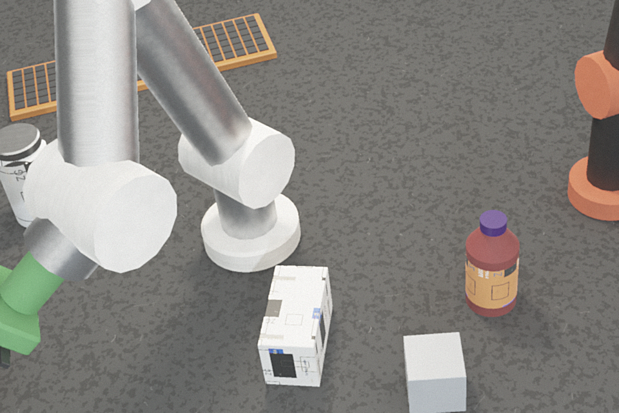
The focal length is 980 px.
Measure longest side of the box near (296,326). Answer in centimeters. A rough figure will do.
14 centimeters
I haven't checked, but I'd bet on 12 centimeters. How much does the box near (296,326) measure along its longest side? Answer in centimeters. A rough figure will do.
14 centimeters
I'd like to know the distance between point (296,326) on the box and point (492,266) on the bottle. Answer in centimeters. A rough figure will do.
23 centimeters
